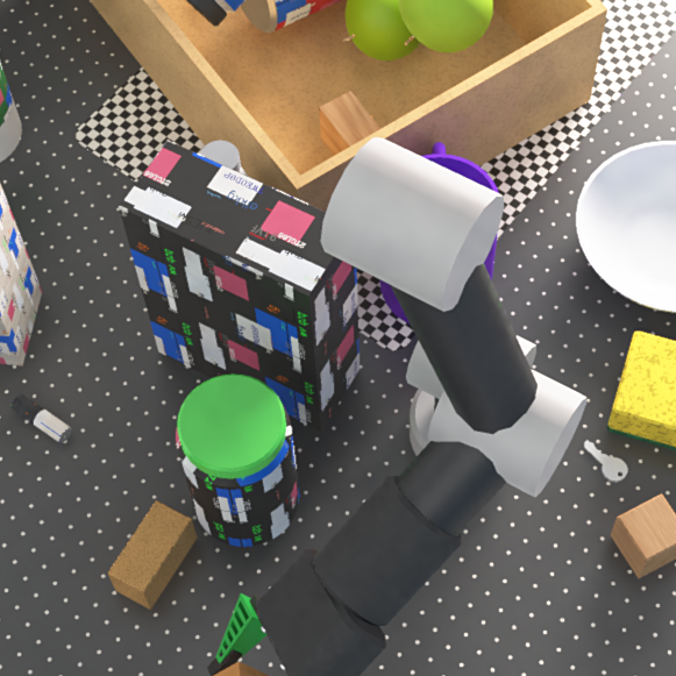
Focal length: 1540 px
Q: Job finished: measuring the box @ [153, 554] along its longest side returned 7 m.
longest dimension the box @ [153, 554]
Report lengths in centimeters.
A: It looks closer to 7 centimetres, so I'd double-check that 7 m.
